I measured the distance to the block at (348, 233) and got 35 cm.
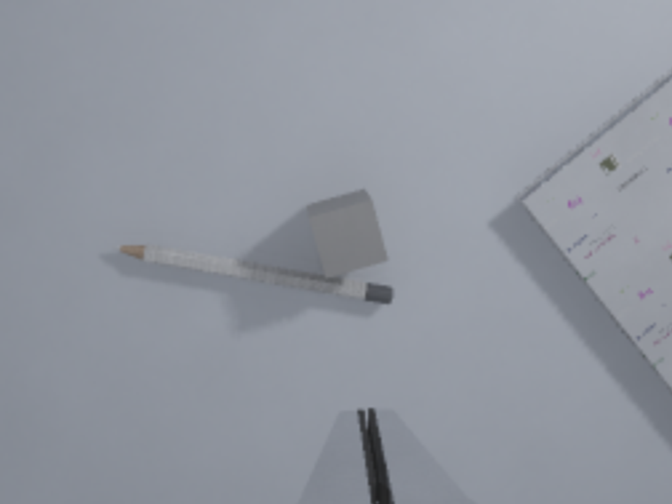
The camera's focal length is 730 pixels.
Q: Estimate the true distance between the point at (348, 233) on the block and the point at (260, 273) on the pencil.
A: 5.5 cm
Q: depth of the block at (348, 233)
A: The answer is 35 cm.
